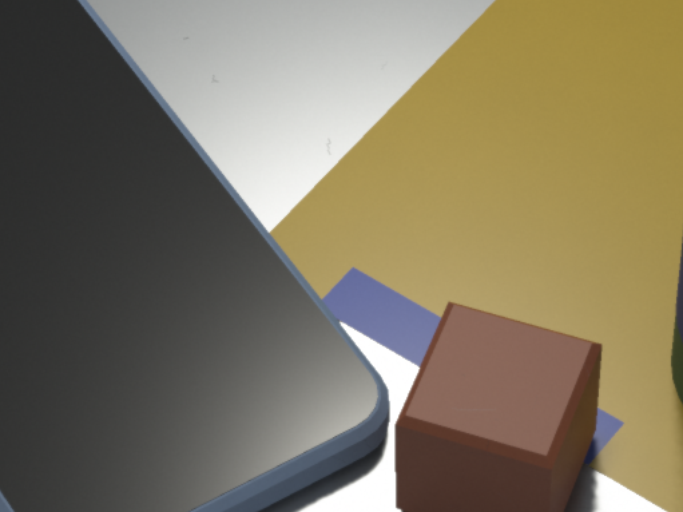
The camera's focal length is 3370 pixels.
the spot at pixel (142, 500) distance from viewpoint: 21.8 inches
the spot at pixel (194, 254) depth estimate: 23.1 inches
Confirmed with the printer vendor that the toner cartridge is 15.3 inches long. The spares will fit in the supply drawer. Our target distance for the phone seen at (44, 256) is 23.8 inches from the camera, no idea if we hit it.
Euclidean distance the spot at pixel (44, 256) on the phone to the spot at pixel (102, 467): 1.8 inches
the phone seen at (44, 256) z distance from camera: 23.1 inches
